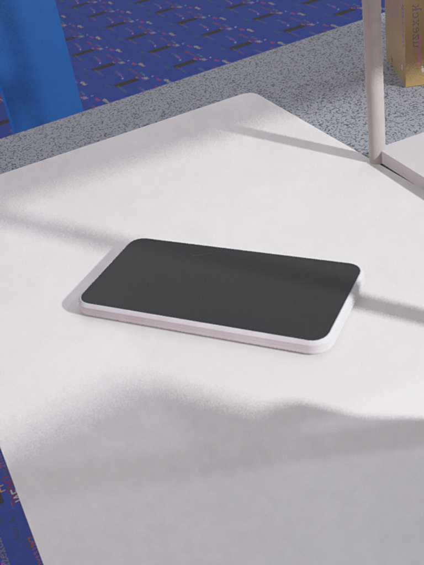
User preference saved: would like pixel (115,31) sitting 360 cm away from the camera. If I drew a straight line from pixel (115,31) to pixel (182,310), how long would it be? 292.1 cm
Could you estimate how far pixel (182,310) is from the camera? 42 cm
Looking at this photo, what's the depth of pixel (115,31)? 314.2 cm
